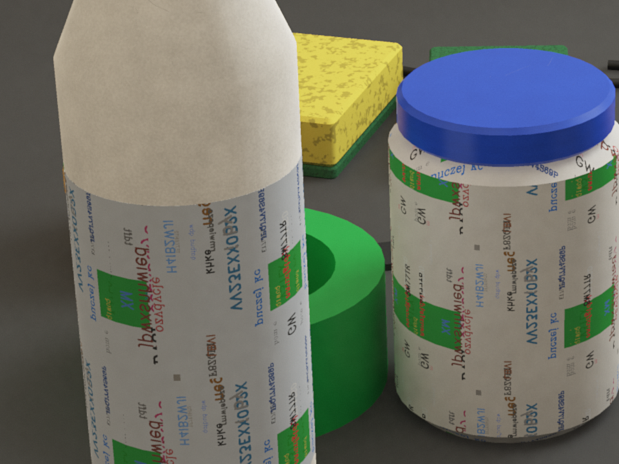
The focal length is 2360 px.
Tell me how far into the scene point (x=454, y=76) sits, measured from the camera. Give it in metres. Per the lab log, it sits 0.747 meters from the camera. Using the given value, 0.747 meters.
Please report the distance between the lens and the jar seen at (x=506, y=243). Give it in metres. It's 0.72 meters away.
